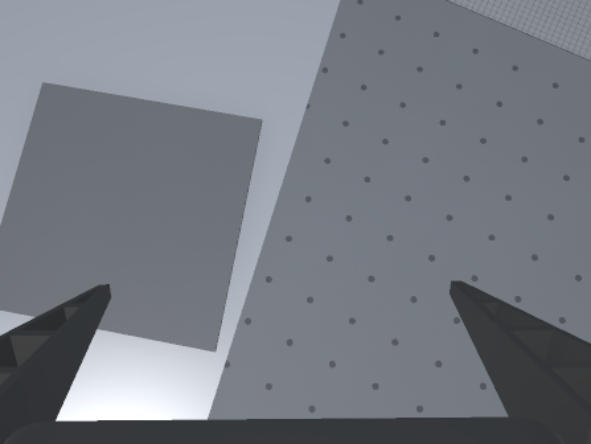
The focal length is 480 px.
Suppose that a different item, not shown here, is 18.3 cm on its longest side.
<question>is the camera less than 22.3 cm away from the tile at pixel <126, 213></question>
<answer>yes</answer>
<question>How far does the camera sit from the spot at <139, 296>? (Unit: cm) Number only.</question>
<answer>16.4</answer>
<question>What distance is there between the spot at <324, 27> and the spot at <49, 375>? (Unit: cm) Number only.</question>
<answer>15.4</answer>
